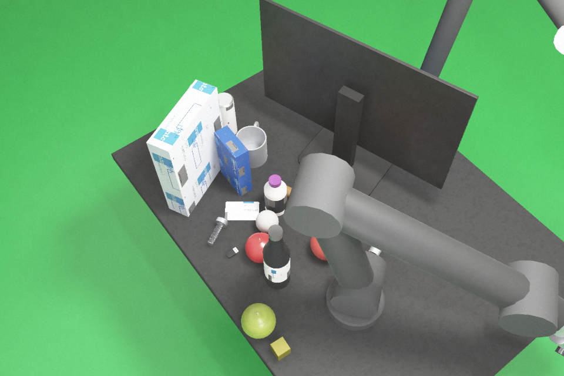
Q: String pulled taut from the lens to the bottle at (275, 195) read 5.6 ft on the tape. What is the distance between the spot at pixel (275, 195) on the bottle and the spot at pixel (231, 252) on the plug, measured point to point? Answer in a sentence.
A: I get 0.7 ft.
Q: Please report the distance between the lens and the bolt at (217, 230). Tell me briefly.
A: 5.7 ft from the camera.
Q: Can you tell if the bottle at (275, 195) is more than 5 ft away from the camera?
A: yes
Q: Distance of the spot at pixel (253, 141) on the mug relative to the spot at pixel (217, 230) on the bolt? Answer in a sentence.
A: I get 1.2 ft.
